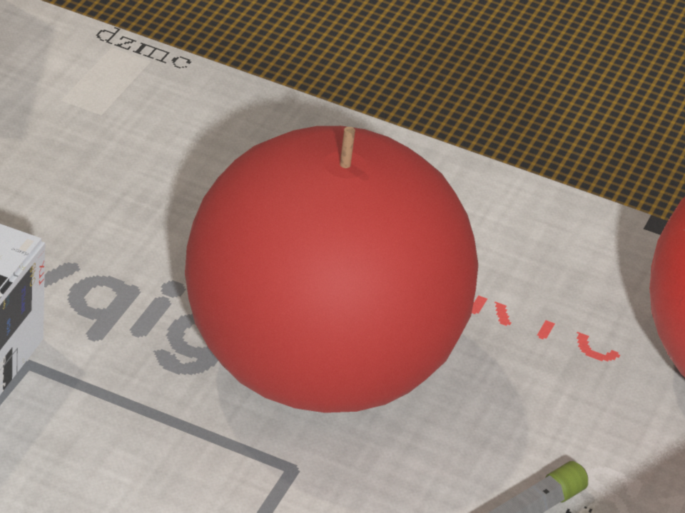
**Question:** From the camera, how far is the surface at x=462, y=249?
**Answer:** 0.536 m

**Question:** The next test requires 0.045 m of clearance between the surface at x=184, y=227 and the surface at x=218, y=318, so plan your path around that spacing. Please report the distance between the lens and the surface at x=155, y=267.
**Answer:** 0.594 m

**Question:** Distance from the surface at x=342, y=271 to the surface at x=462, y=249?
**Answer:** 0.034 m

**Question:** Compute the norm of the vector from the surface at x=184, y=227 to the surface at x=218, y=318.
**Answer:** 0.08 m

